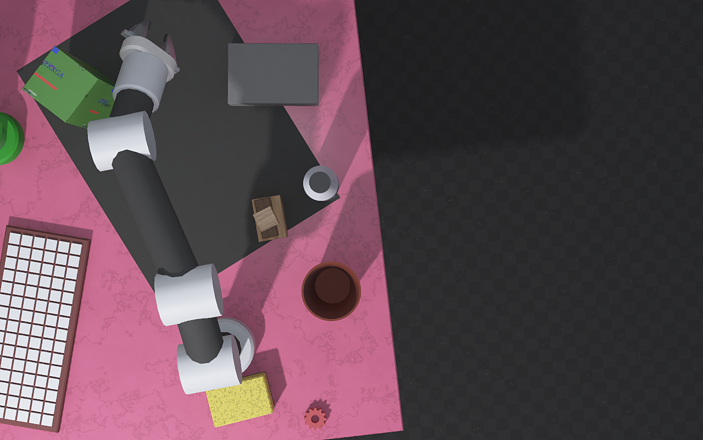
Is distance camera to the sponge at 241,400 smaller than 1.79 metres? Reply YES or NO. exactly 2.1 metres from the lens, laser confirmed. NO
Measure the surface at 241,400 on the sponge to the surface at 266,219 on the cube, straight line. 0.38 metres
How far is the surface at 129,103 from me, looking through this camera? 1.88 metres
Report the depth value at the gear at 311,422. 2.14 metres
